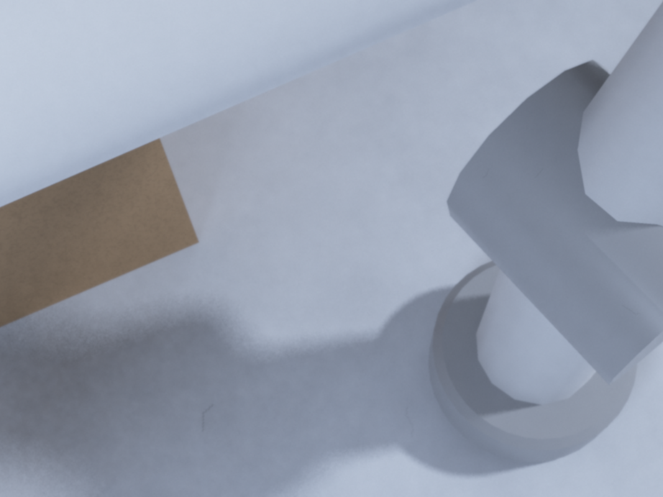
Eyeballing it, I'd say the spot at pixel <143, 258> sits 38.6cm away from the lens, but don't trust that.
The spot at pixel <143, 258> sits 47cm from the camera.
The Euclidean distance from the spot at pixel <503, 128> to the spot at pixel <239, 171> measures 23.8cm.
